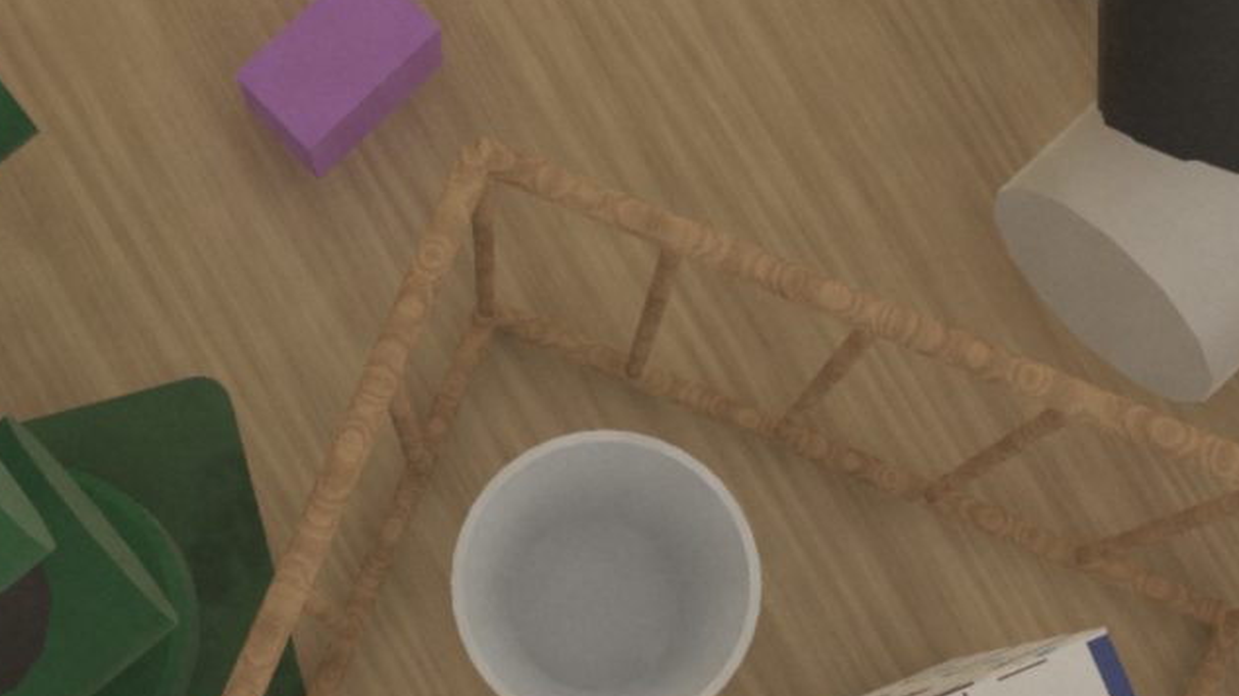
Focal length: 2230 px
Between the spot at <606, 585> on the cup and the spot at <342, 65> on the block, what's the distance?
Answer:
183 mm
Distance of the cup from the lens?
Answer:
707 mm
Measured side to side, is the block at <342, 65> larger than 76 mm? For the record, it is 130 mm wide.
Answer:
Yes
